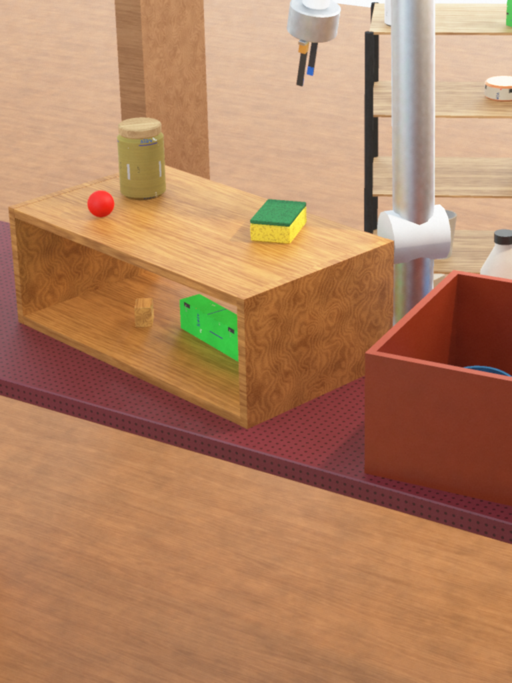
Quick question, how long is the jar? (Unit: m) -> 0.12m
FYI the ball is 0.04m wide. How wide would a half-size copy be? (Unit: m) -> 0.02m
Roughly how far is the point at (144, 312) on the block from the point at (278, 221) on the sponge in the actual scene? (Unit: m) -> 0.31m
